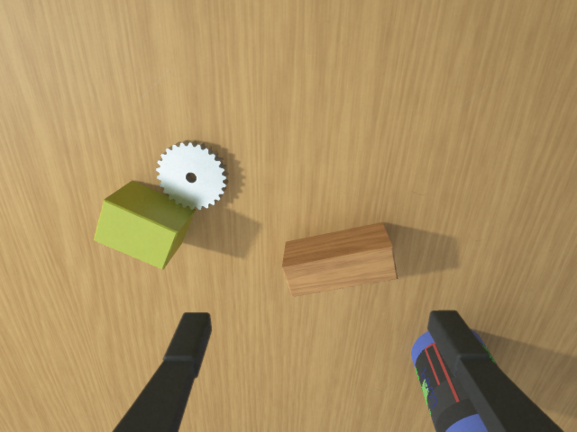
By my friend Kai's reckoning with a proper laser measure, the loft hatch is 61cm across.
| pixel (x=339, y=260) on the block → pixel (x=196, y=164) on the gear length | 13cm |
